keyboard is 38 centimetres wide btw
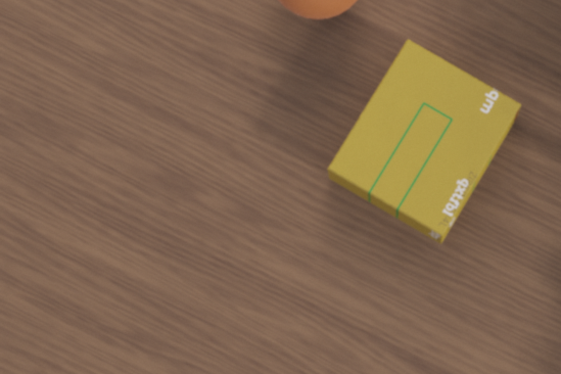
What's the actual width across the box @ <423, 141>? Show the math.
Depth ≈ 97.7 cm
Edge pixels: (366, 106), (481, 175)
Apparent size = √((481 − 366)² + (175 − 106)²) = 134 px
Focal length ≈ 1790 px
Actual size = depth × apparent size / focal length = 97.7 × 134 / 1790 = 7.3 cm
